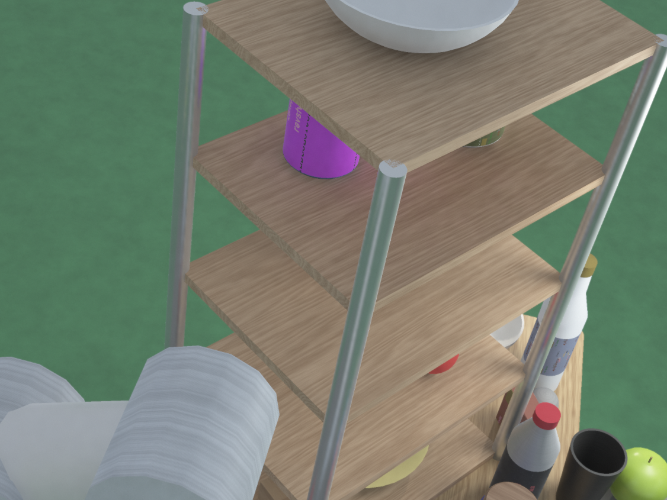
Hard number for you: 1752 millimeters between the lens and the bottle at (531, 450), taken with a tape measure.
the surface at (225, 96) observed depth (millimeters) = 4304
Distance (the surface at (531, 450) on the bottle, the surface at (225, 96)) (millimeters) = 2797
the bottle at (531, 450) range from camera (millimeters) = 1752
